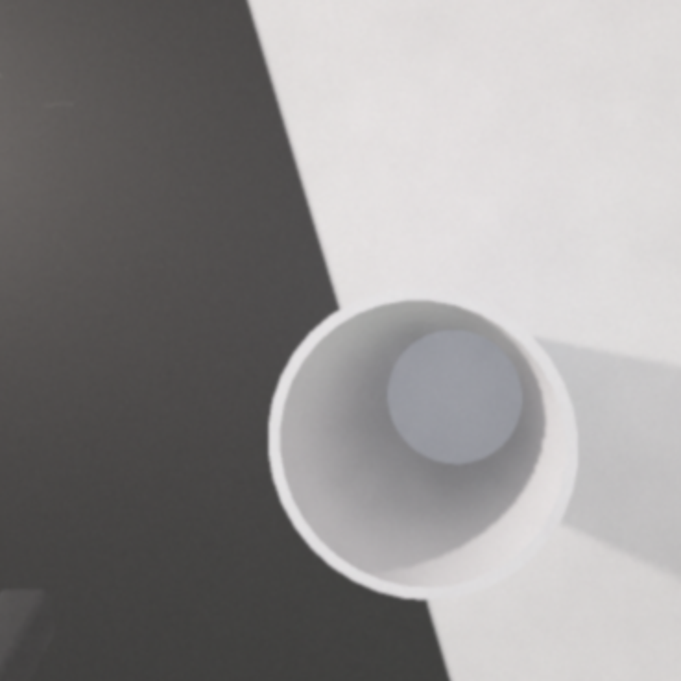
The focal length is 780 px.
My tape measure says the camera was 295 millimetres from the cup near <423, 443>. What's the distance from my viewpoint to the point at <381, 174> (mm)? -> Roughly 297 millimetres
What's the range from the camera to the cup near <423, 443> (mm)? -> 295 millimetres
